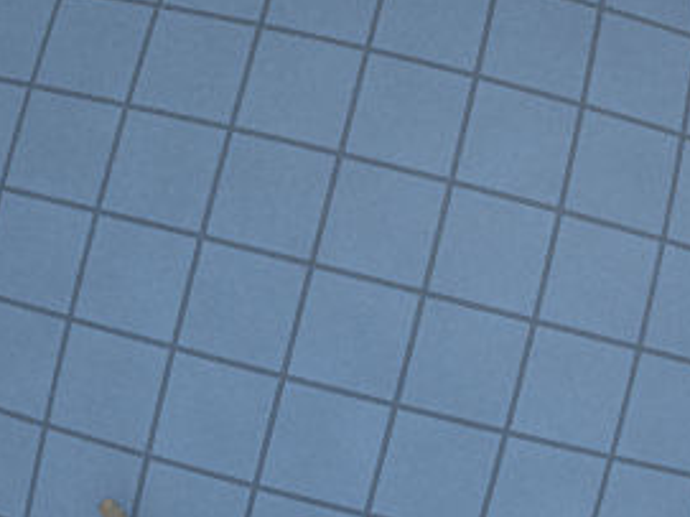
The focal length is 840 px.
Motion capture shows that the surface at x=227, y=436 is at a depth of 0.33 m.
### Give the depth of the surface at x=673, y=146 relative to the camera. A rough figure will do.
0.34 m.

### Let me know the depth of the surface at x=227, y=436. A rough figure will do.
0.33 m.

